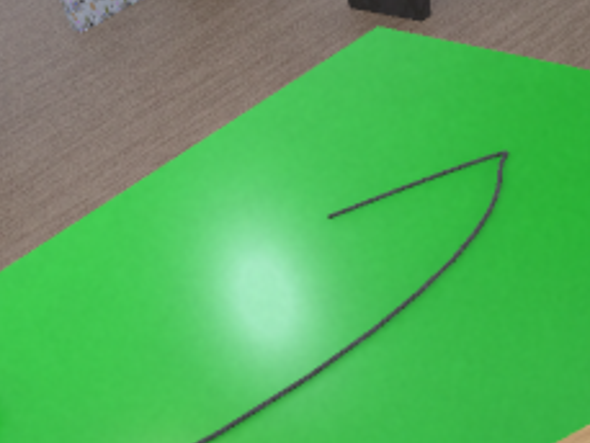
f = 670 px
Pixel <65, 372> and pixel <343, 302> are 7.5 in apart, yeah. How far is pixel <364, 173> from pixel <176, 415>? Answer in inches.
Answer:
9.7 in
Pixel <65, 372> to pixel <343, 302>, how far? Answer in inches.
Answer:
7.5 in
